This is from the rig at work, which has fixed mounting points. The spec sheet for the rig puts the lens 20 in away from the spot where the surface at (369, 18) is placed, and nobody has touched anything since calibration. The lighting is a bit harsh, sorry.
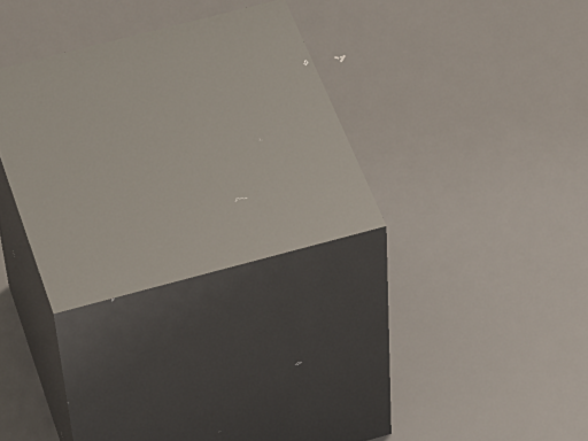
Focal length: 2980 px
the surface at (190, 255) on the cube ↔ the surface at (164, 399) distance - 1 in
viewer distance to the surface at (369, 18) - 20 in
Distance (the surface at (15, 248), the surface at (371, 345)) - 2 in
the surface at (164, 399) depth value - 17 in
